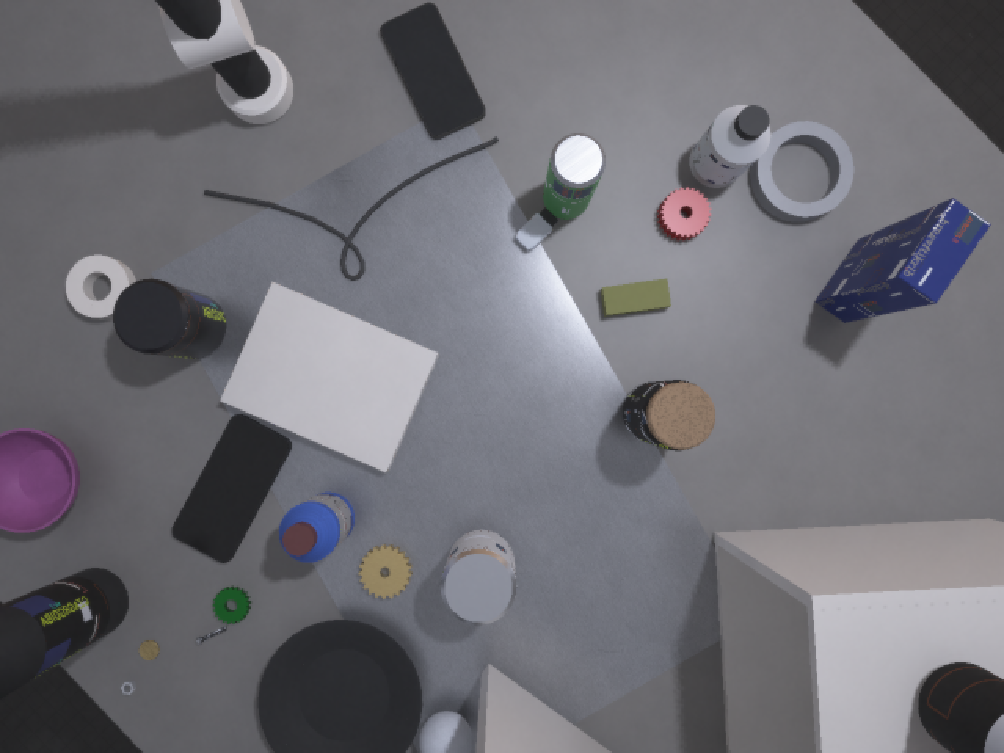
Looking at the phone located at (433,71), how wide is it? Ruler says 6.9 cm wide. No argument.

6.9 cm.

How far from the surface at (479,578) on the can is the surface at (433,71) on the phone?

About 55.4 cm.

